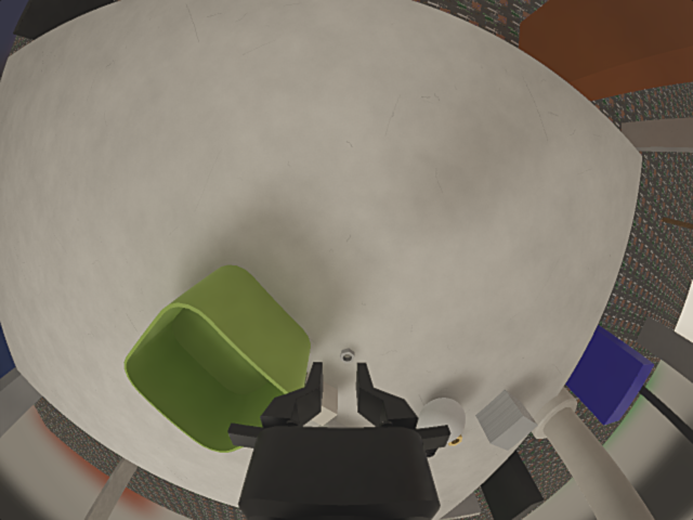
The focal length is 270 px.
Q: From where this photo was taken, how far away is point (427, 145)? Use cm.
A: Maybe 20.4 cm.
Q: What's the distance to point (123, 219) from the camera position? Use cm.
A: Roughly 21.3 cm from the viewpoint.
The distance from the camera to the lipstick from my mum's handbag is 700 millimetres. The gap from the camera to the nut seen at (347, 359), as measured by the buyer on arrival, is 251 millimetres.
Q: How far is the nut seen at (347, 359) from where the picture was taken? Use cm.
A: It's 25.1 cm away.
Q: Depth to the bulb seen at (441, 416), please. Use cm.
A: It's 23.1 cm away.
